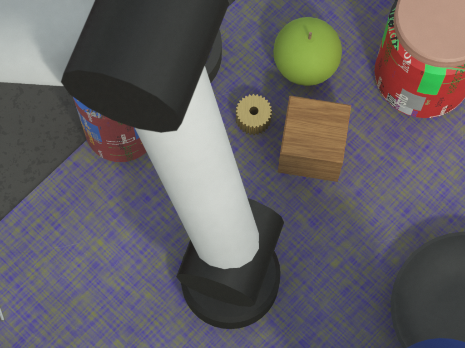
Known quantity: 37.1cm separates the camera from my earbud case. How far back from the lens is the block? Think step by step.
Actual span ≈ 5.2 cm
Edges: (283, 133), (345, 143)
Span in the image = √((345 − 283)² + (143 − 133)²) = 63 px
Focal length ≈ 1210 px
Depth = focal length × actual span ÷ span in the image = 1210 × 5.2 ÷ 63 = 99.9 cm
